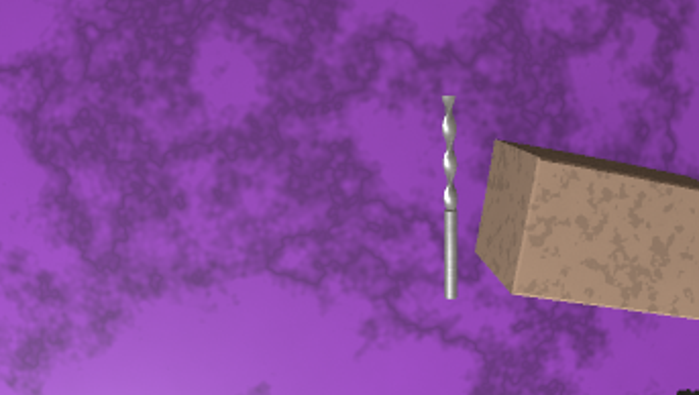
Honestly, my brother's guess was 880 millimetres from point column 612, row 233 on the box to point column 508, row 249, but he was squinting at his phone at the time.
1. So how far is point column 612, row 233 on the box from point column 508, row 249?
Around 32 millimetres.
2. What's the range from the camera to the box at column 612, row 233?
Around 215 millimetres.
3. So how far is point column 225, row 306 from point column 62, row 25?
Around 117 millimetres.
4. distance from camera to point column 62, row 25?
Around 249 millimetres.
